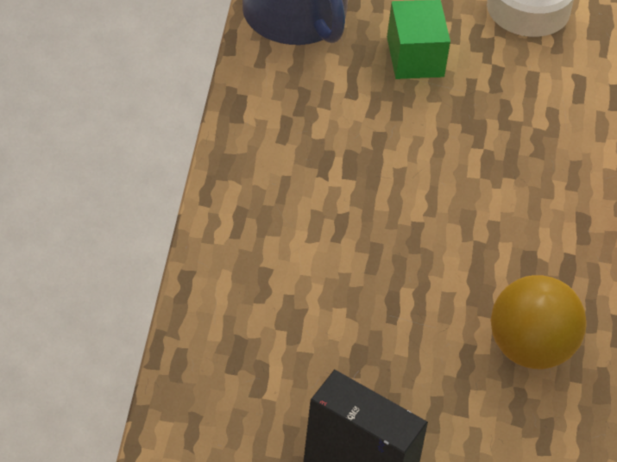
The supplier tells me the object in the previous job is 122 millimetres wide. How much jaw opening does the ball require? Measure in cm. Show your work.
Distance: about 127.0 cm
Endpoints: (491, 321), (585, 321)
Apparent span = 585 - 491 = 94 px
Focal length: about 1810 px
Physical span = distance * apparent span / focal length = 127.0 * 94 / 1810 = 6.6 cm
